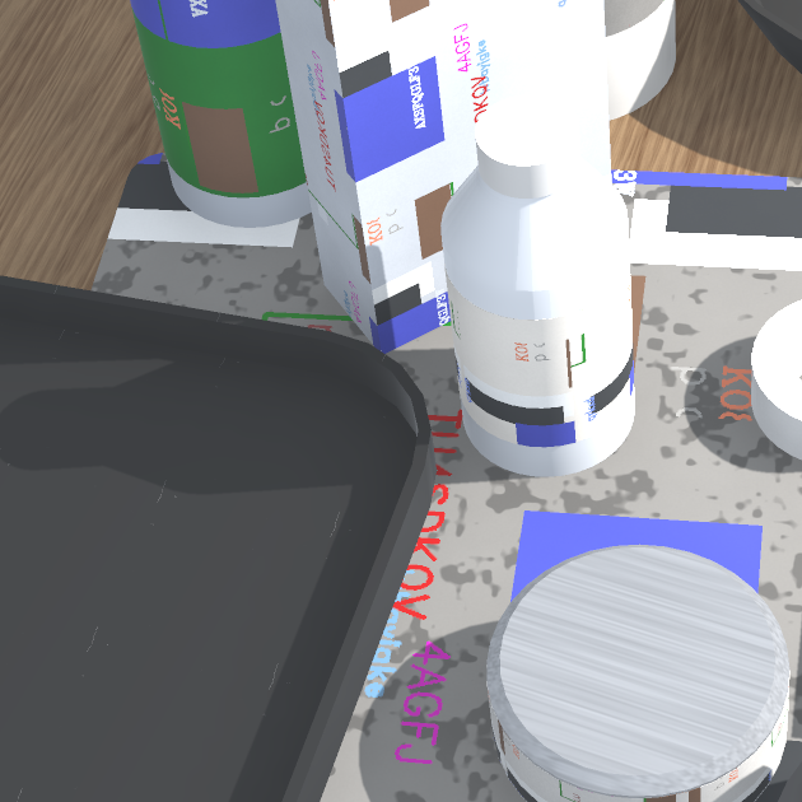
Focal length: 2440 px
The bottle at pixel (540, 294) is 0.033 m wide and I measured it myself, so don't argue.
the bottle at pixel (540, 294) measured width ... 0.033 m.
